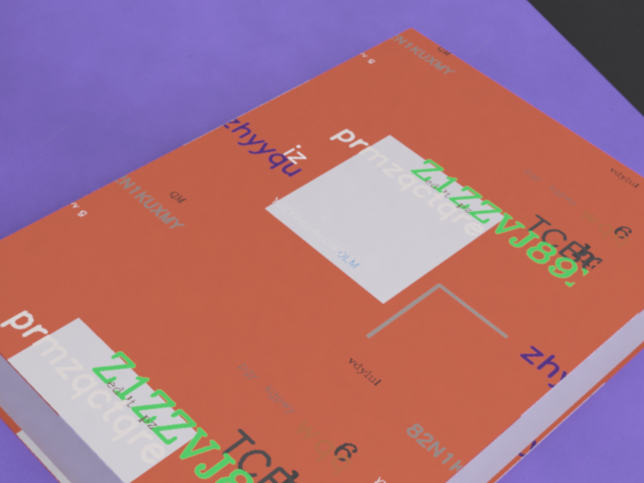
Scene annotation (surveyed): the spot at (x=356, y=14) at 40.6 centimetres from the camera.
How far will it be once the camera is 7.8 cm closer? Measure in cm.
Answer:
32.8 cm
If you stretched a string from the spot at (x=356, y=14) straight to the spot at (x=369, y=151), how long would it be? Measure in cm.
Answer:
11.2 cm
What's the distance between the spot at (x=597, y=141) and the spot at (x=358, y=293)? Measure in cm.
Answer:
13.6 cm
